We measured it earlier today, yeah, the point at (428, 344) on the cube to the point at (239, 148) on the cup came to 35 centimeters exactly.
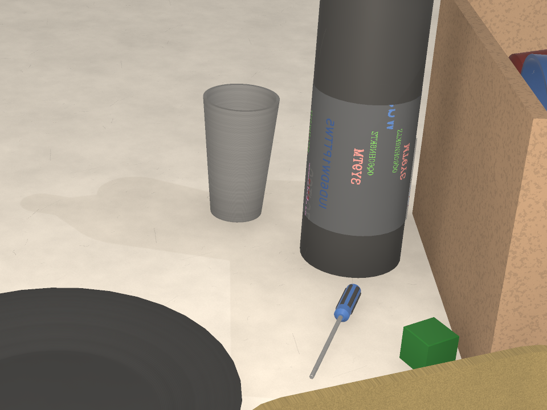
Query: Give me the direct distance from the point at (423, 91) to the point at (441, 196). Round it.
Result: 58 centimeters
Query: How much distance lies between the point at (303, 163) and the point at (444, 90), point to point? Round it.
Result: 32 centimeters
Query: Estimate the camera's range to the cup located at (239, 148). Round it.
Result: 123 centimeters
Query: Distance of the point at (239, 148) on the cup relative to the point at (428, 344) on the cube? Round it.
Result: 35 centimeters
